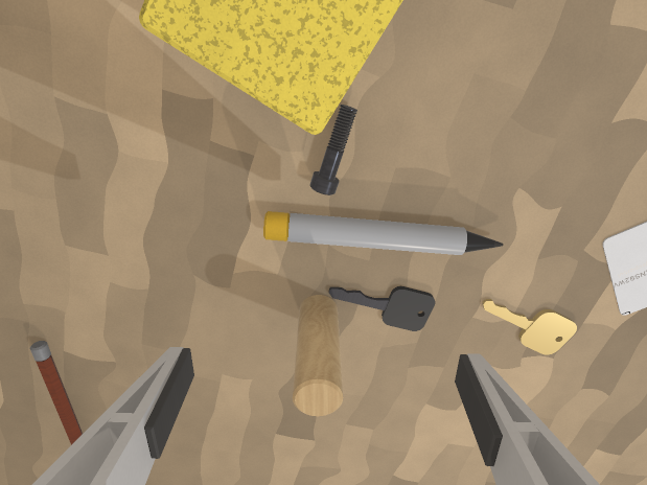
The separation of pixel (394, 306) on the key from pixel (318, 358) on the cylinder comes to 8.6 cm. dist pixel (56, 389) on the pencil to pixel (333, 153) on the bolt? I get 29.4 cm.
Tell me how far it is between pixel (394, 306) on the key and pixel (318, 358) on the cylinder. I get 8.6 cm.
